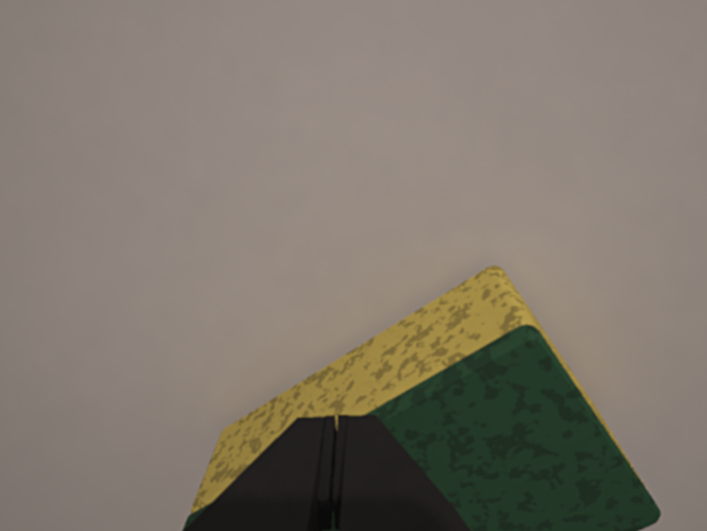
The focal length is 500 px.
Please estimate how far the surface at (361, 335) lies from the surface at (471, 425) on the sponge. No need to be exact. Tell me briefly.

I'd say 5 centimeters.

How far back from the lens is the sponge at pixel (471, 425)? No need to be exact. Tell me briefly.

Close to 12 centimeters.

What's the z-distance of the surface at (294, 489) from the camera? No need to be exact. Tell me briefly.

Depth: 9 centimeters.

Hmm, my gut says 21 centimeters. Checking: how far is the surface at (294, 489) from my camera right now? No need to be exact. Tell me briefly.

Maybe 9 centimeters.

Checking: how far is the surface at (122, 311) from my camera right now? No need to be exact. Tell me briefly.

16 centimeters from the camera.

